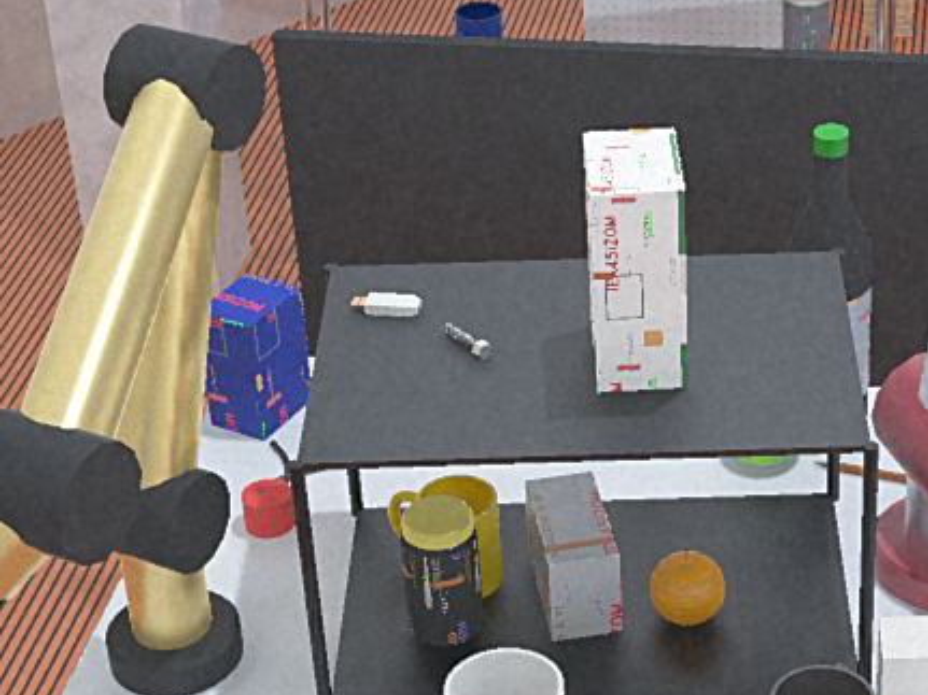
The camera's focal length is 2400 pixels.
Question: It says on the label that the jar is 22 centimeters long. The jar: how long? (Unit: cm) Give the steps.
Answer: Physical size = 22.0 cm (as stated)
So the length is 22.0 cm.
